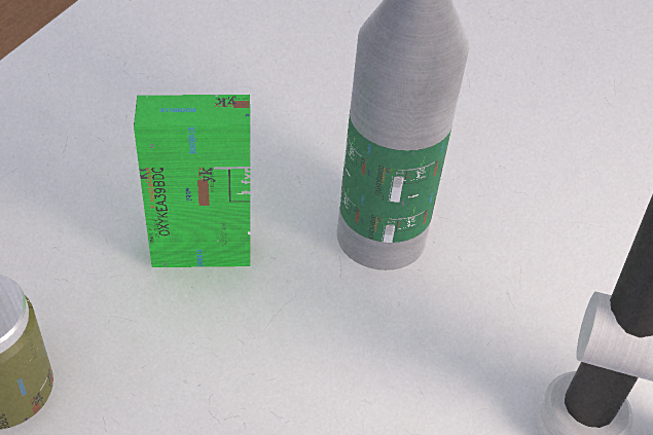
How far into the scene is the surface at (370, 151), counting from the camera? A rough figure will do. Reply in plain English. Approximately 74cm.
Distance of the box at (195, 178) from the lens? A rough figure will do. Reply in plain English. Estimated at 75cm.
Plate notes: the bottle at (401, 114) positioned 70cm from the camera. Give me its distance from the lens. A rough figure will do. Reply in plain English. 70cm from the camera.
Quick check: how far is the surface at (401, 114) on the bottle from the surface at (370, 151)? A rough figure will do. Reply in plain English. Straight line: 5cm.
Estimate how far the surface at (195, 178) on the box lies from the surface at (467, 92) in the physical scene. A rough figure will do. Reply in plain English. It comes to 41cm.
